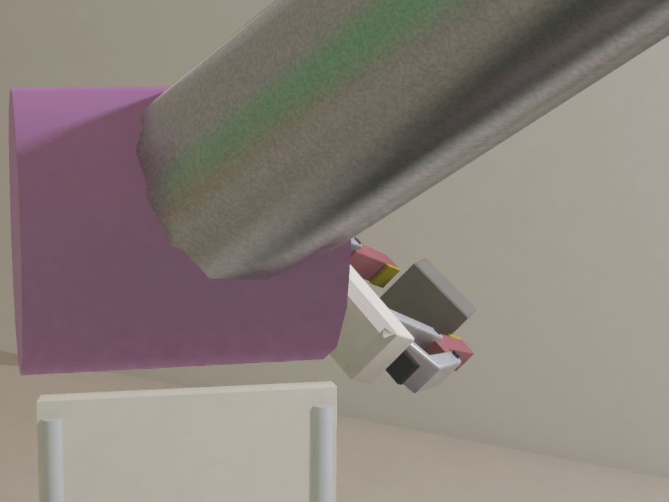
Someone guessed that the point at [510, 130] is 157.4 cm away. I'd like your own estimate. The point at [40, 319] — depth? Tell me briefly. 51.6 cm.
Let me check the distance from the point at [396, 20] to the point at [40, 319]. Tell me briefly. 16.5 cm
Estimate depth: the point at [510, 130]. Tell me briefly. It's about 47 cm away.
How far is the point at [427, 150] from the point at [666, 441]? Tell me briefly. It comes to 411.1 cm.
